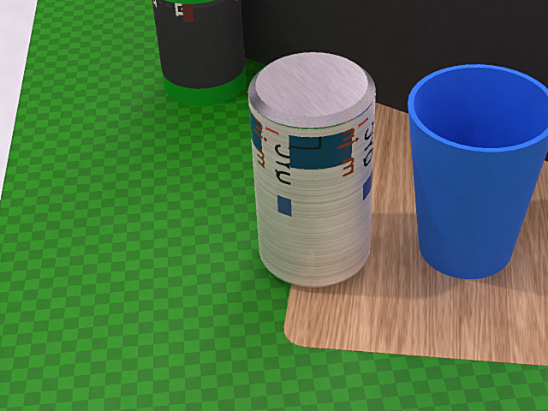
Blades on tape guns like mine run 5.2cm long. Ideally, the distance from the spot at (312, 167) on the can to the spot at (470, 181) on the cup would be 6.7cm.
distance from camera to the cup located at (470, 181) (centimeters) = 50.2
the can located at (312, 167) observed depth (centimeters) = 49.7
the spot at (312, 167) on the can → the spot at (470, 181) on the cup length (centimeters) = 8.2
